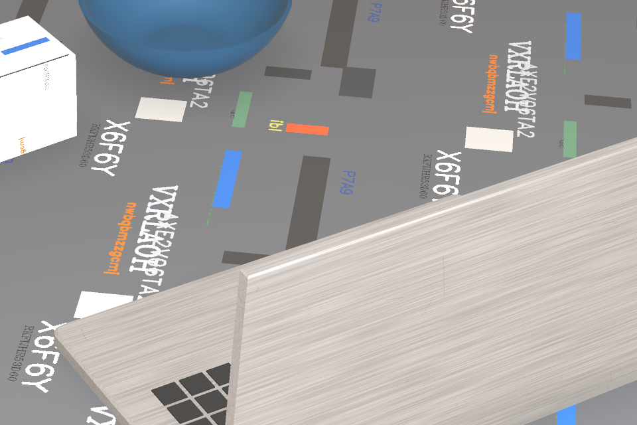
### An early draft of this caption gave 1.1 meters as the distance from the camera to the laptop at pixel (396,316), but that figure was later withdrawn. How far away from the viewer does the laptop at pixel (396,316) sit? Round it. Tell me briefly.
Depth: 1.3 meters.

